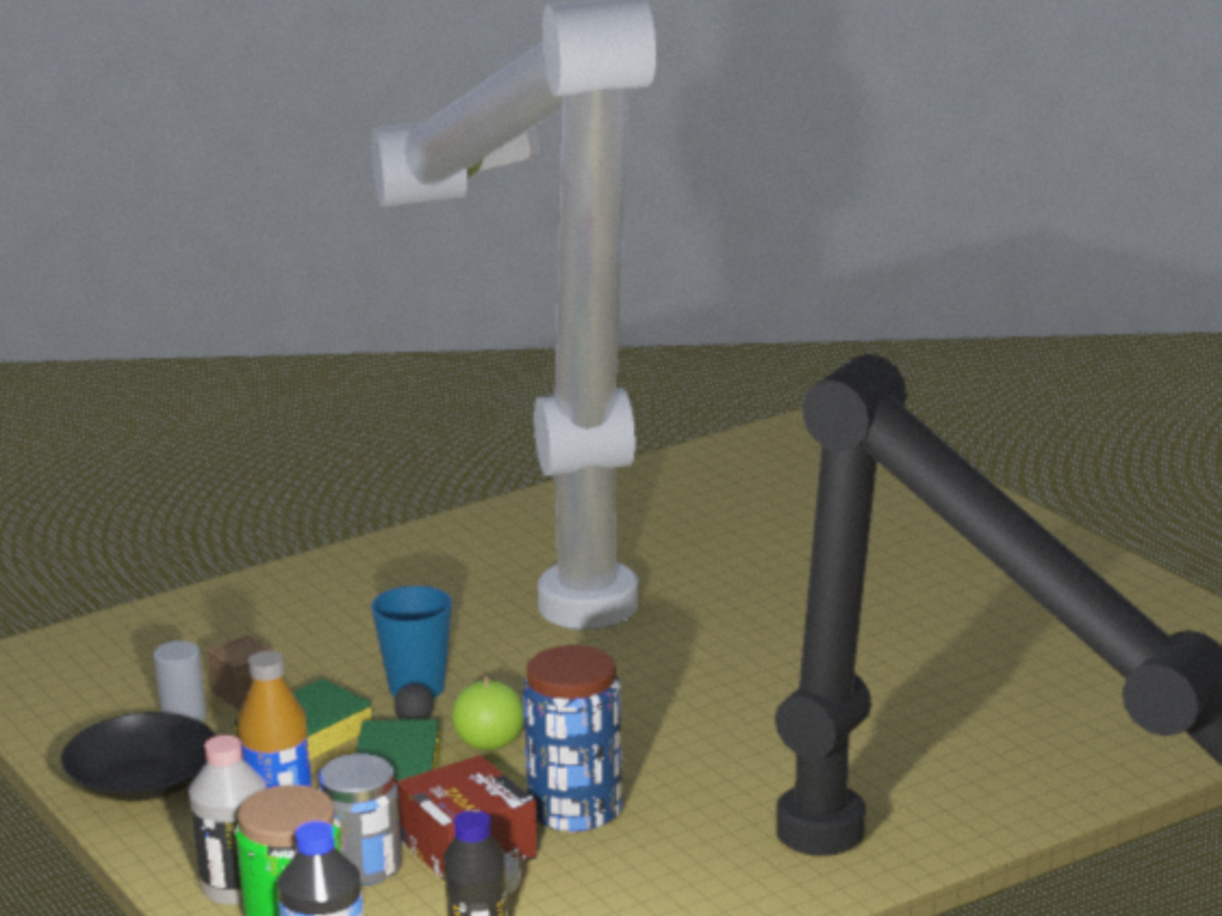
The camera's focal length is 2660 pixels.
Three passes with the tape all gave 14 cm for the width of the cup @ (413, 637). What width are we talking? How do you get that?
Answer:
Actual size = 14.0 cm (your figure)
So the width is 14.0 cm.
